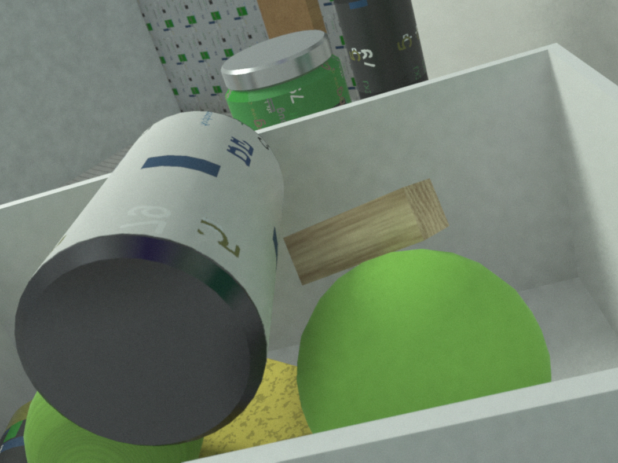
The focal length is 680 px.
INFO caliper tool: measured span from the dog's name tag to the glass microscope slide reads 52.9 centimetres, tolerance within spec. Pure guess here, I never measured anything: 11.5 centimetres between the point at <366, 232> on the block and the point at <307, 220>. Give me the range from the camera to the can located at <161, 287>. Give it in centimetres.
It's about 16.6 centimetres away.

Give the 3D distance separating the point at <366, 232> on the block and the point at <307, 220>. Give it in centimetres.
It's about 10.5 centimetres.

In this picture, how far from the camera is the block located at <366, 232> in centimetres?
Somewhere near 22.3 centimetres.

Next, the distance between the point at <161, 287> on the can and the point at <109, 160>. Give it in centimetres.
I get 408.9 centimetres.

